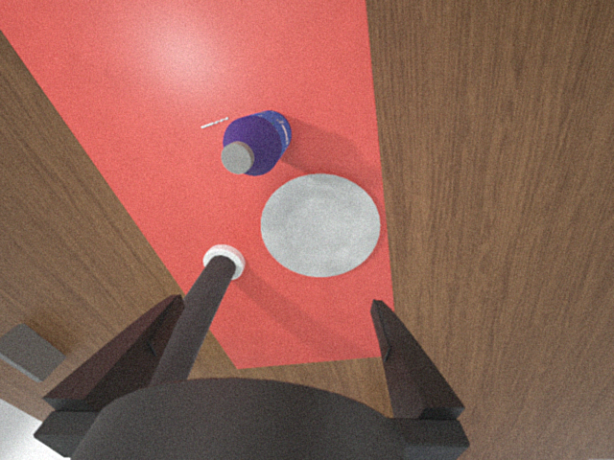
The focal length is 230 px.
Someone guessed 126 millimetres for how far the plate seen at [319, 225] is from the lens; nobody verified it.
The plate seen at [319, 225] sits 473 millimetres from the camera.
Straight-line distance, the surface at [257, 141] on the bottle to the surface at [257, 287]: 410 millimetres.
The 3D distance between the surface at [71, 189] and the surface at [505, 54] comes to 2268 millimetres.
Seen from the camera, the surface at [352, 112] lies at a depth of 370 millimetres.
